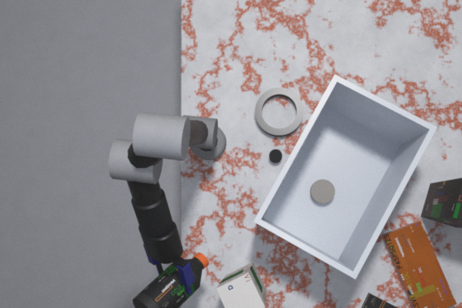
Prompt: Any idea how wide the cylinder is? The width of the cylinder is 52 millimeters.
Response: 52 millimeters

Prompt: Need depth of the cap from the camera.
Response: Around 1143 millimeters

